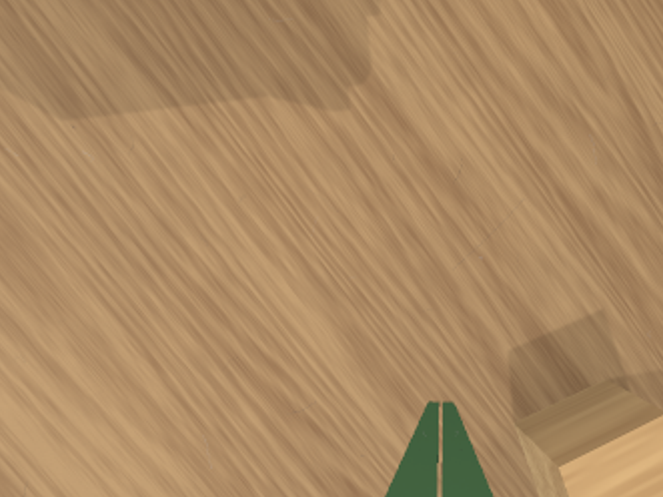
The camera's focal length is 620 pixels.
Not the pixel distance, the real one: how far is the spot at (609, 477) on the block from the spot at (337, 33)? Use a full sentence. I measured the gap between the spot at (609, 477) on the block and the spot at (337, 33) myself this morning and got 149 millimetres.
Measured point to point, the spot at (609, 477) on the block and the spot at (337, 33) are 149 millimetres apart.
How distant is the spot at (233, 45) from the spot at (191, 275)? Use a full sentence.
The spot at (191, 275) and the spot at (233, 45) are 67 millimetres apart.
